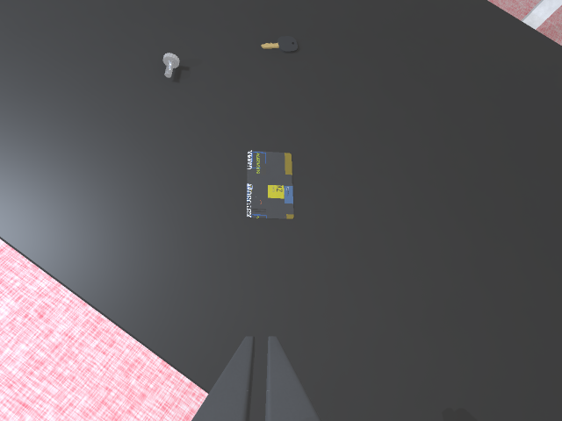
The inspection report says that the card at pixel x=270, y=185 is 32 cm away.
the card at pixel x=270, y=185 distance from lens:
32 cm
